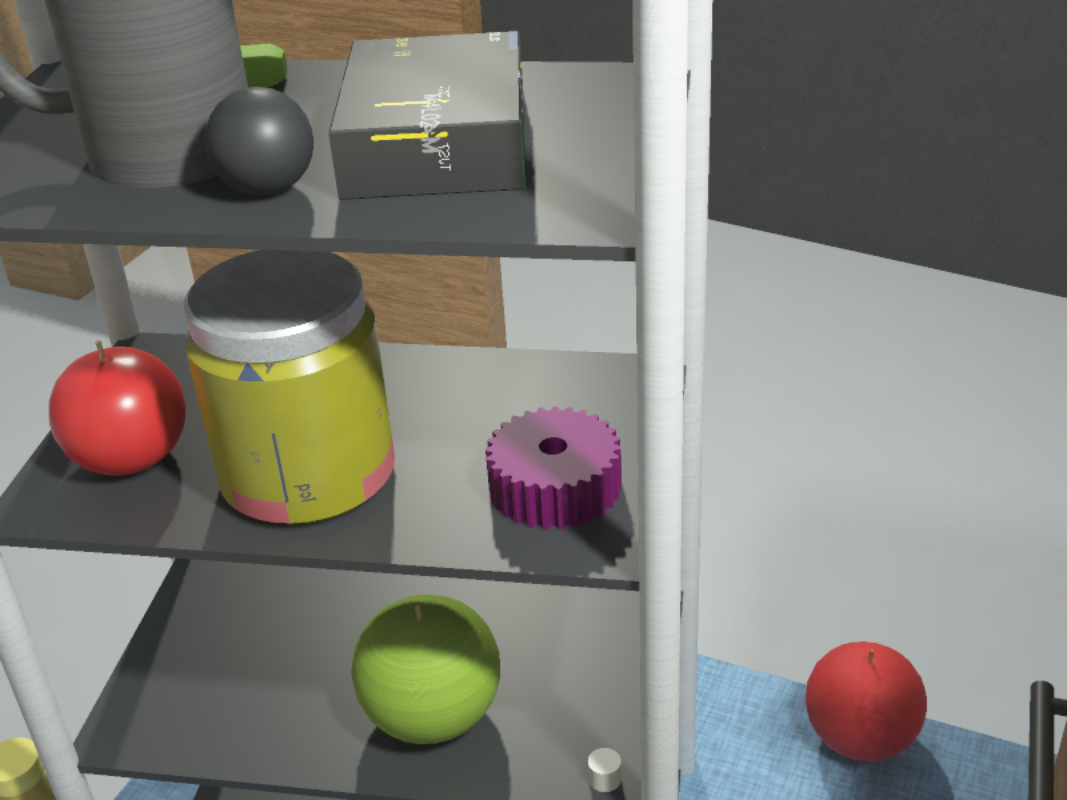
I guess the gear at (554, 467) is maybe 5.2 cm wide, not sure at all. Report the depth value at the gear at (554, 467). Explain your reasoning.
Actual size ≈ 5.8 cm
Endpoints: (487, 468), (620, 468)
Size in the image = 620 − 487 = 133 px
Focal length ≈ 1340 px
Distance = focal length × actual size / size in the image = 1340 × 5.8 / 133 = 58.4 cm
